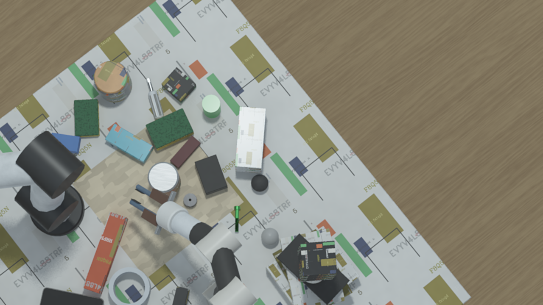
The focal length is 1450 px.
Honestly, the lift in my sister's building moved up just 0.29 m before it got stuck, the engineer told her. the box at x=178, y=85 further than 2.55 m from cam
Yes
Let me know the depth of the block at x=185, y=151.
3.53 m
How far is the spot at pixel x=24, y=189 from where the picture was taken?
3.29 m
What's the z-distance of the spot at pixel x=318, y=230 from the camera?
3.43 m
